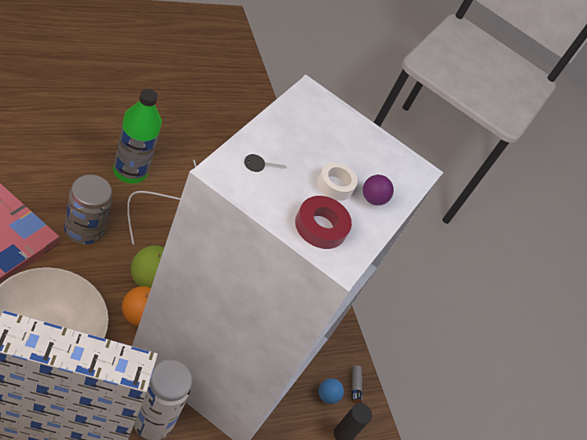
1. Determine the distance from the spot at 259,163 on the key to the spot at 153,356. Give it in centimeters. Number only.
28.3
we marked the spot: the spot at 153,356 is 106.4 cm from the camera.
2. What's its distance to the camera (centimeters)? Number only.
106.4
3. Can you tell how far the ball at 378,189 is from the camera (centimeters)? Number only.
102.9
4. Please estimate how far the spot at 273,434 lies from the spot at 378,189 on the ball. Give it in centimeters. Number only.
52.6
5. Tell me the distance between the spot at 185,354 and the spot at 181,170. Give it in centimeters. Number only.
48.3
